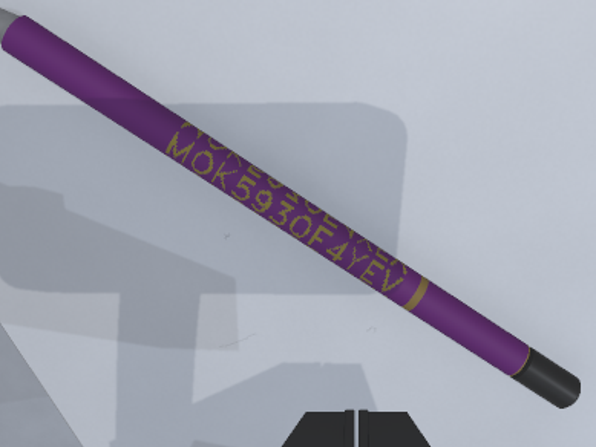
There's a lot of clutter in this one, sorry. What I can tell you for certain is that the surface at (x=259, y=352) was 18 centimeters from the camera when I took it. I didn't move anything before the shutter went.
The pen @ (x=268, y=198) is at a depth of 15.5 centimeters.
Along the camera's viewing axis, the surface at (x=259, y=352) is 18 centimeters out.
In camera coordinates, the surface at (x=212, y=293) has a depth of 17.6 centimeters.
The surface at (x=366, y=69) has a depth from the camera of 15.1 centimeters.
